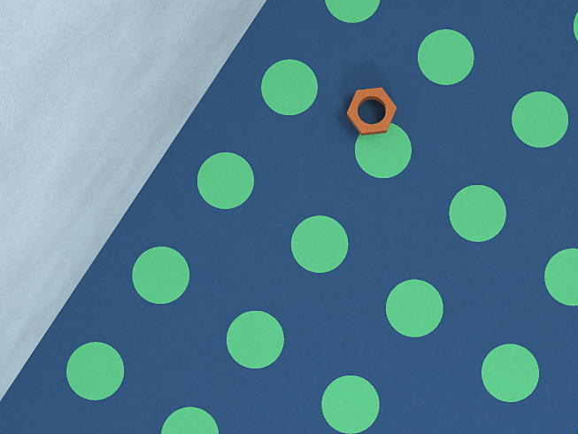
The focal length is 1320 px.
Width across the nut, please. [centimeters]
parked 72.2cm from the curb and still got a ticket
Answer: 1.3
